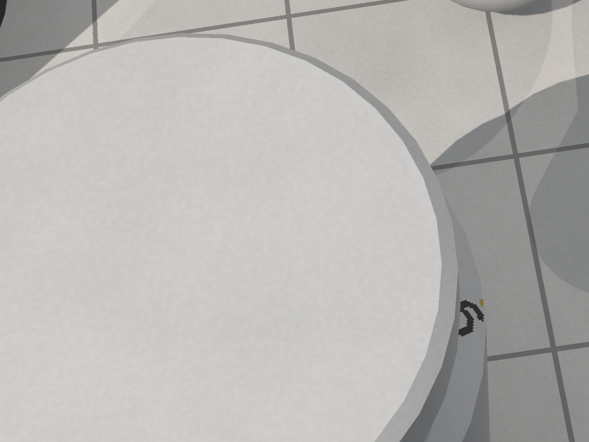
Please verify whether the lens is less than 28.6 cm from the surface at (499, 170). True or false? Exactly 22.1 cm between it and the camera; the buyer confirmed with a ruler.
True.
